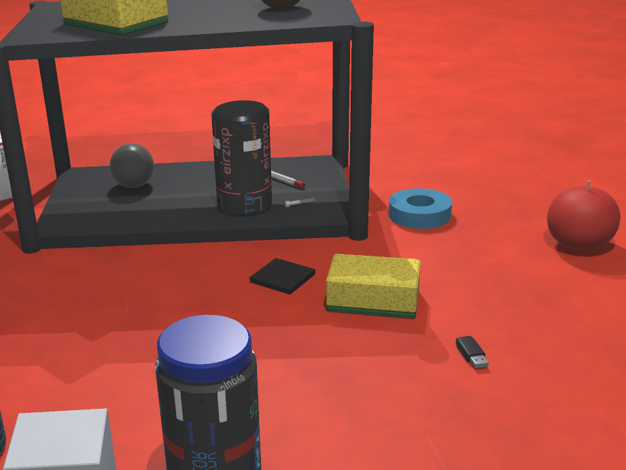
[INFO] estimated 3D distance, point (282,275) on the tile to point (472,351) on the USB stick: 9 inches.
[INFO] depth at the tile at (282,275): 36 inches.
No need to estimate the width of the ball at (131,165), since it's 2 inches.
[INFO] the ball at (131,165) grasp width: 2 inches.
